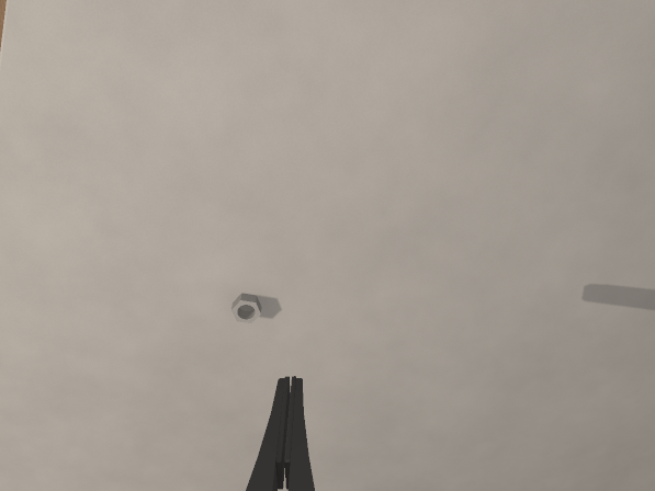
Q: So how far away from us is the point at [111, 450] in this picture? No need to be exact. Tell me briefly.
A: Roughly 0.3 m.
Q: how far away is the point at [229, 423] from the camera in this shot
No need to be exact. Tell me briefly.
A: Depth: 0.3 m.
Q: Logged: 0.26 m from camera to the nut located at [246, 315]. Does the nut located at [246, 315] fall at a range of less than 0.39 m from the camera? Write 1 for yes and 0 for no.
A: 1
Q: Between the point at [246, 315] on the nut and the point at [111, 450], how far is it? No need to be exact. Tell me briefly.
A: Straight line: 0.17 m.
